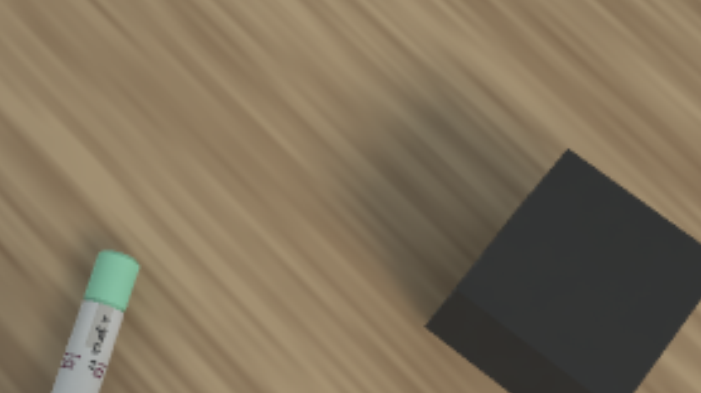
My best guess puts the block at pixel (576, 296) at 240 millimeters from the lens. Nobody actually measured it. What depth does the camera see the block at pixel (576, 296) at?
203 millimeters.

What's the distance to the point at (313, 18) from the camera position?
262 millimeters.

